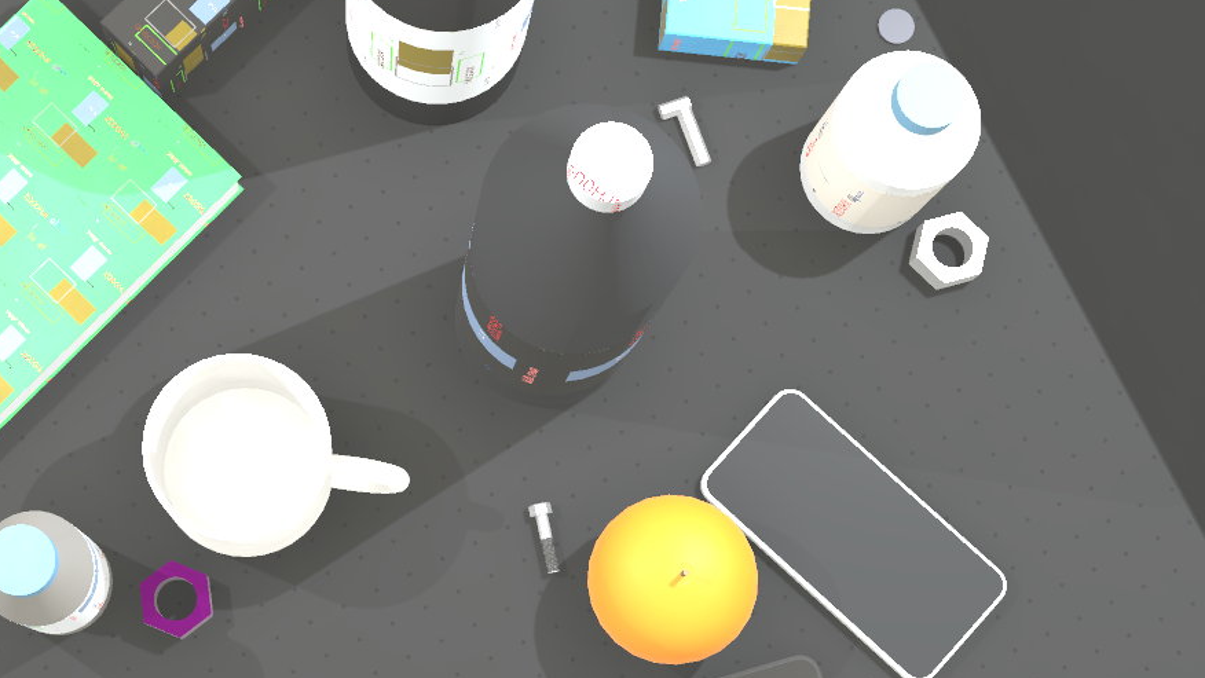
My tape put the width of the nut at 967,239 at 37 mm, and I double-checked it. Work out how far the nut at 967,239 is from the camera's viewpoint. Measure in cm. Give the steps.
True size = 3.7 cm (your figure)
Endpoints: (920, 224), (976, 276)
Apparent size = sqrt((976 - 920)**2 + (276 - 224)**2) = 76 px
Focal length ~ 2350 px
Depth = focal length * true size / apparent size = 2350 * 3.7 / 76 = 114.4 cm
